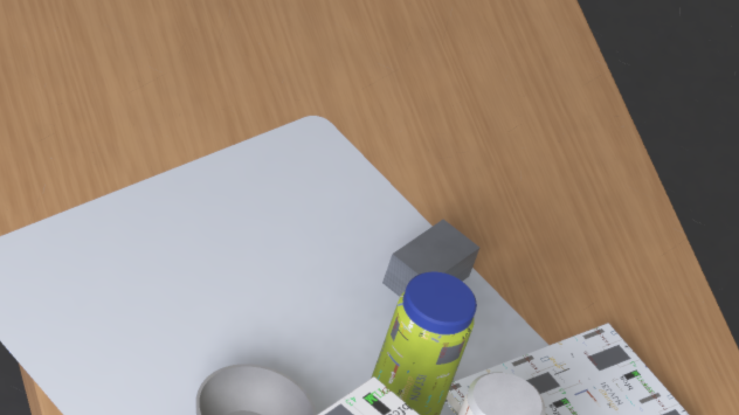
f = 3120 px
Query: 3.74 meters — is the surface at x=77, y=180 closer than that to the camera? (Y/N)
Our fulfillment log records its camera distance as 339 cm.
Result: Y
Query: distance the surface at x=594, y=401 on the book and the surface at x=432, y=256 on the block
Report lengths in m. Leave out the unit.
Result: 0.24
